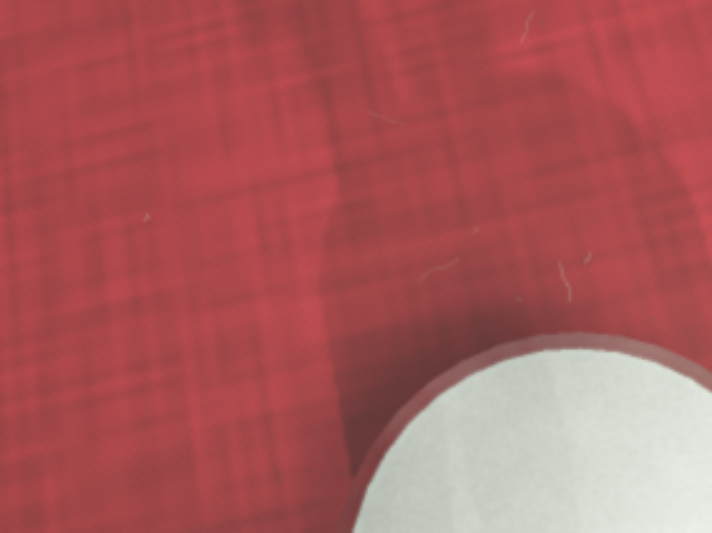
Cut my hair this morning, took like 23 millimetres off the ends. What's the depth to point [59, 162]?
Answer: 224 millimetres
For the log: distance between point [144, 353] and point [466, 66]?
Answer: 101 millimetres
